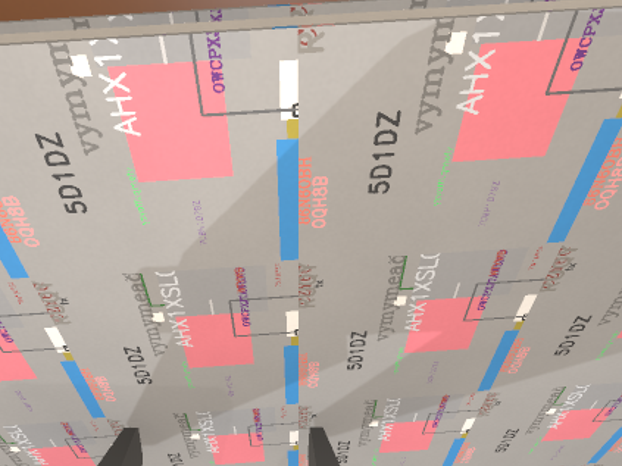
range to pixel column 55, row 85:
62 mm
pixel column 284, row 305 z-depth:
94 mm
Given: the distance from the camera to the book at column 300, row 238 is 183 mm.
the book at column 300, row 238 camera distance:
183 mm
